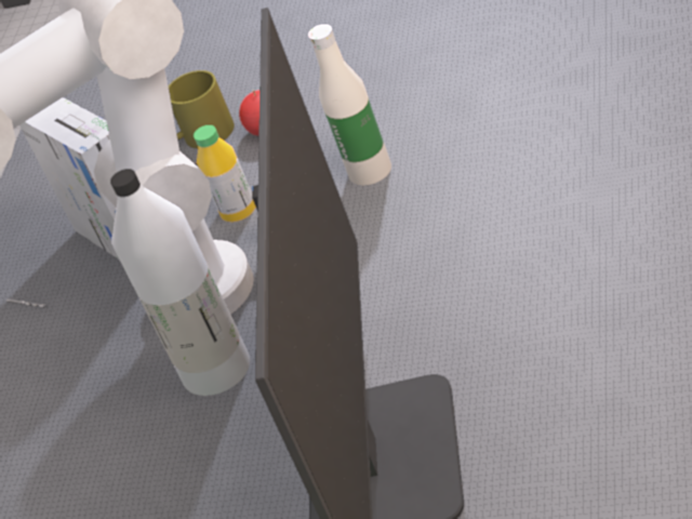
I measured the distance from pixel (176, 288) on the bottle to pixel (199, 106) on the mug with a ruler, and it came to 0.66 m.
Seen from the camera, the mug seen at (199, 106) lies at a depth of 3.02 m.
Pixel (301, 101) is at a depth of 2.38 m.
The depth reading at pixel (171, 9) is 2.4 m.
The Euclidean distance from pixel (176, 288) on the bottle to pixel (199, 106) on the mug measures 0.66 m.
